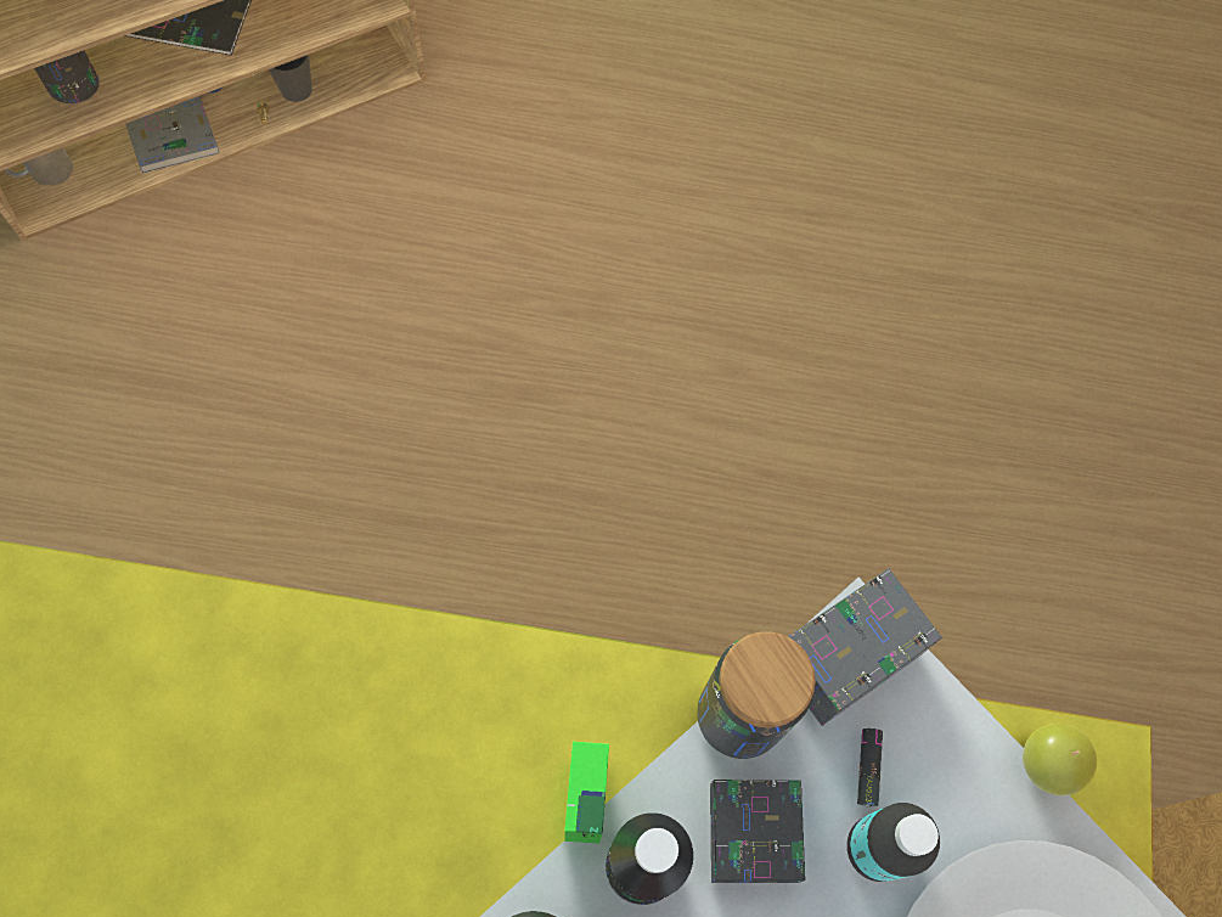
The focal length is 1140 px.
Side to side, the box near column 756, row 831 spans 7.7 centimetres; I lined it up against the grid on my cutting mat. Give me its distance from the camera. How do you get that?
True span = 7.7 cm, as given
Edges: (710, 831), (803, 831)
Span in the image = 803 − 710 = 93 px
Depth = focal length × true span ÷ span in the image = 1140 × 7.7 ÷ 93 = 94.4 cm
